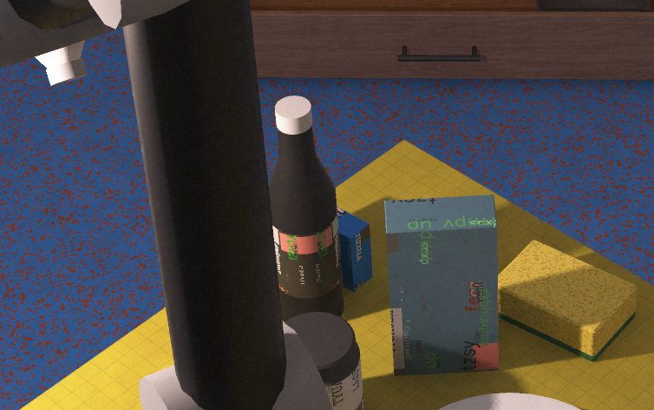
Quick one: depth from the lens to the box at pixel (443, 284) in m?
1.8 metres
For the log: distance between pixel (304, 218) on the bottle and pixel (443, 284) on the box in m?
0.13 metres
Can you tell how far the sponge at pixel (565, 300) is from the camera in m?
1.88 metres
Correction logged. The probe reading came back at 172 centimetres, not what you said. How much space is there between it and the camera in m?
1.72 metres
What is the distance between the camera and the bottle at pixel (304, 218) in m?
1.68 metres
